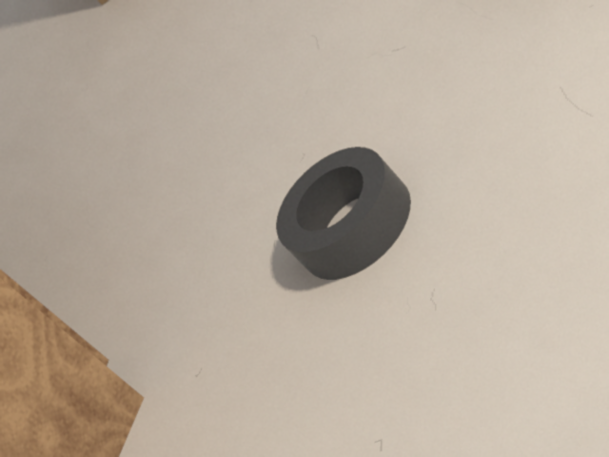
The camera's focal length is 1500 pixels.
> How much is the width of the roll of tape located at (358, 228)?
2 inches.
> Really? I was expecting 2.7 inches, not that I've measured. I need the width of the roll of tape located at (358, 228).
2 inches.
